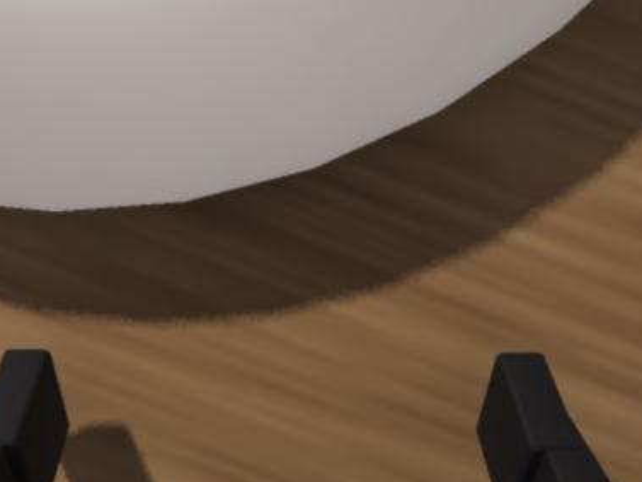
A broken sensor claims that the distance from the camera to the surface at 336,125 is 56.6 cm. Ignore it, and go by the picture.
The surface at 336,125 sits 10.7 cm from the camera.
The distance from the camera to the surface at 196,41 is 10.7 cm.
